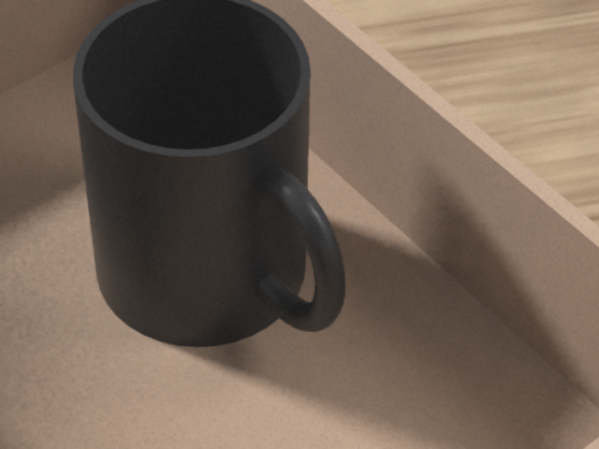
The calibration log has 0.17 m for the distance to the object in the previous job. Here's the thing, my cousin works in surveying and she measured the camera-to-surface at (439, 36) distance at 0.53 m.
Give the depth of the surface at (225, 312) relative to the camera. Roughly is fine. That's 0.44 m.
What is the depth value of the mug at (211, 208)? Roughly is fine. That's 0.41 m.
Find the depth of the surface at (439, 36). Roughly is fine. 0.53 m, going by the figure you gave.
